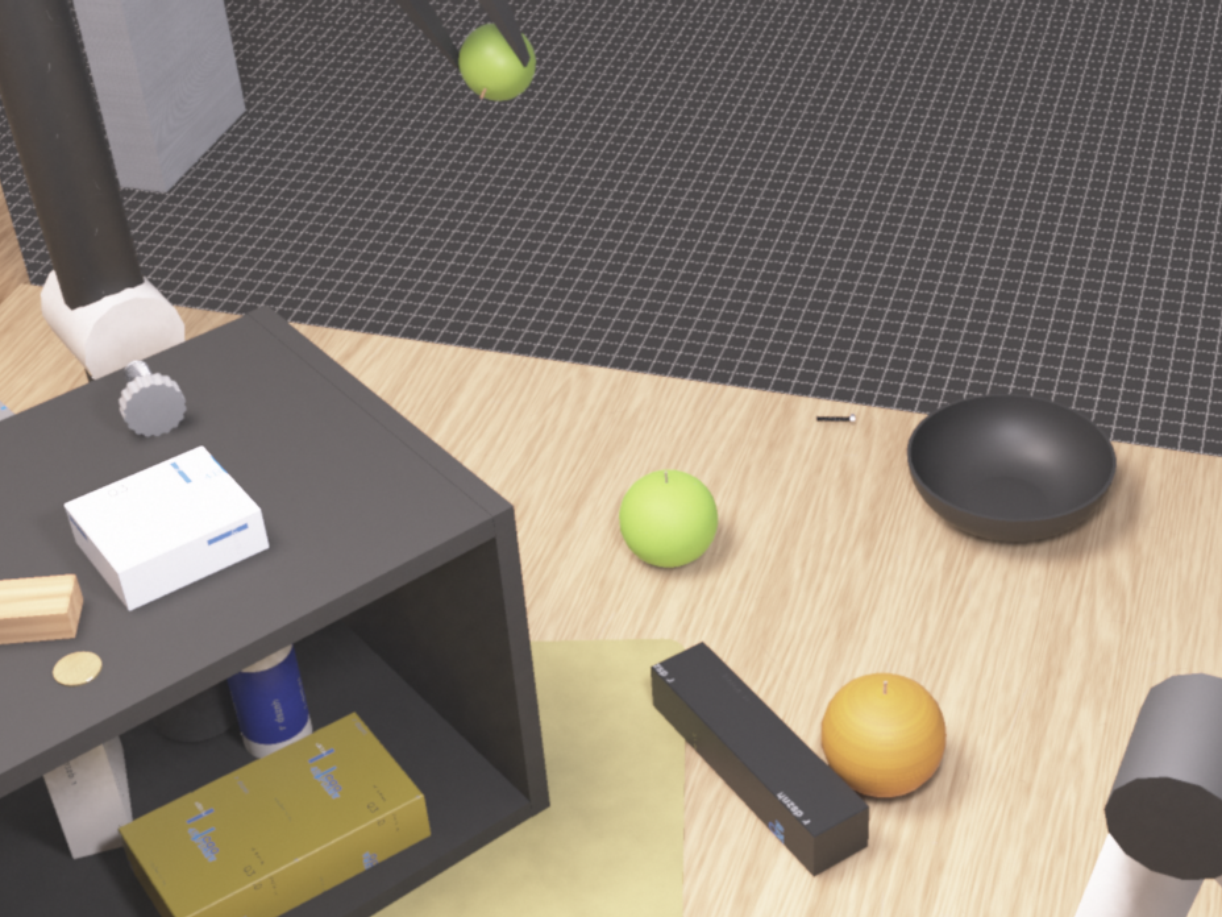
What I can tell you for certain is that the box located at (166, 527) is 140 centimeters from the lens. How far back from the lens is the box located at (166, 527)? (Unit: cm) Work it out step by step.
Distance from the camera = 140.0 cm (given)
No estimate is needed, so the answer is 140.0 cm.
